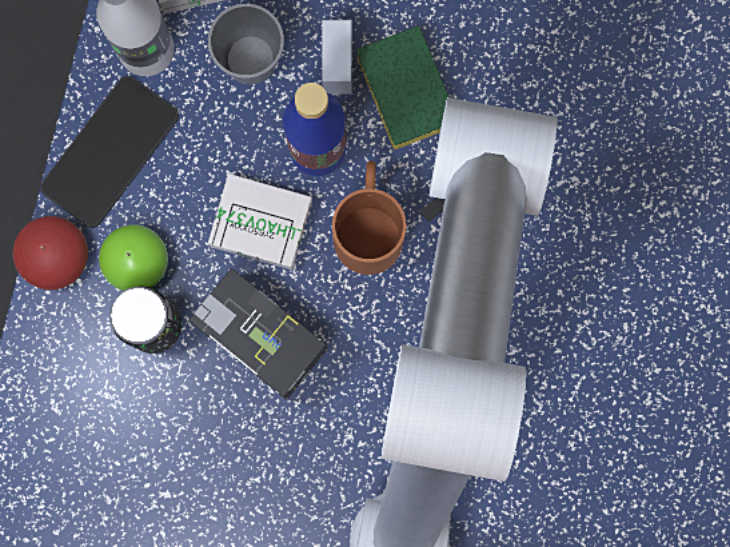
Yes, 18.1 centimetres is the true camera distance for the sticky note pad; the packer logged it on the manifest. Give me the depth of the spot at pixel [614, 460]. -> It's roughly 163.5 centimetres from the lens.
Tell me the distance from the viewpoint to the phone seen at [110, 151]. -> The camera is 166.2 centimetres from the phone seen at [110, 151].
